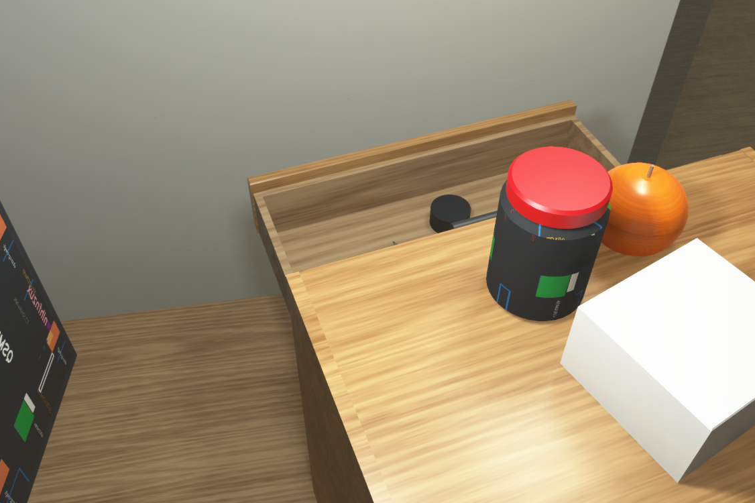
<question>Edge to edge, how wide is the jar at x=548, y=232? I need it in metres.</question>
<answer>Approx. 0.066 m</answer>
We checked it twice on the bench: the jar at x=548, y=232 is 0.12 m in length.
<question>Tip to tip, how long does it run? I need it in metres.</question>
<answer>0.12 m</answer>
